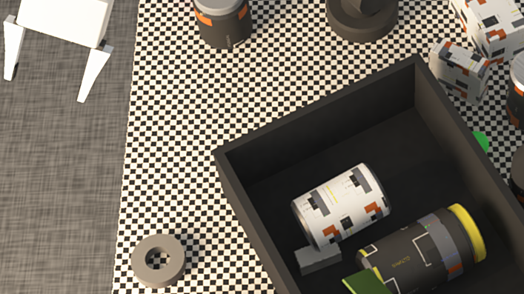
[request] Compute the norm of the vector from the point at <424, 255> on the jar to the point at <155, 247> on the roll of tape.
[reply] Looks like 0.36 meters.
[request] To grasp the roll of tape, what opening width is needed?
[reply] It measures about 0.07 meters.
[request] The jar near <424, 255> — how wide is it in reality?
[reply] It's about 0.08 meters across.
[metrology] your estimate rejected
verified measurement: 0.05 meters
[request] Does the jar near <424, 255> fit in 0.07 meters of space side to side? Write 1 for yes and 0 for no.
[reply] 1
